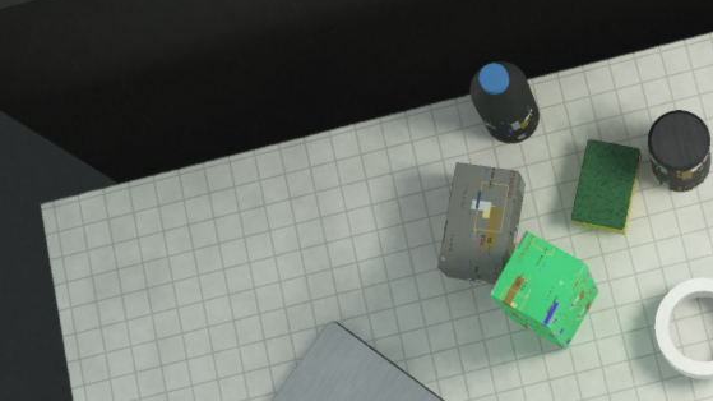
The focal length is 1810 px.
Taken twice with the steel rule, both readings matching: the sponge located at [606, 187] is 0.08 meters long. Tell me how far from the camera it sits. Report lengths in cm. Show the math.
True span ≈ 8.0 cm (as stated)
Edge pixels: (597, 229), (615, 144)
Apparent span = √((615 − 597)² + (229 − 144)²) = 87 px
Distance = focal length × true span ÷ apparent span = 1810 × 8.0 ÷ 87 = 166.4 cm
